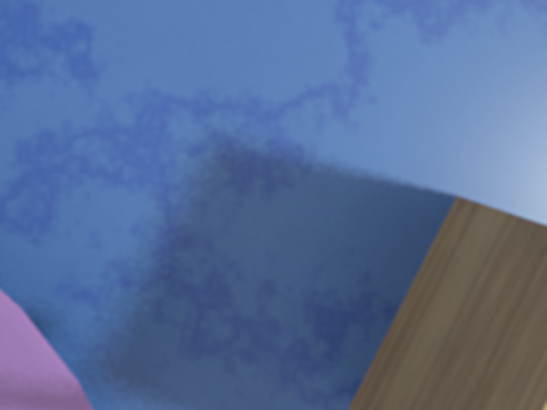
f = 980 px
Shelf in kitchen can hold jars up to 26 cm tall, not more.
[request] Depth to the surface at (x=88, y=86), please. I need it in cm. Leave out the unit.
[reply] 18.5
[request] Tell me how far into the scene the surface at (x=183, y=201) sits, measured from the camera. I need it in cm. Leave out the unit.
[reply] 19.4
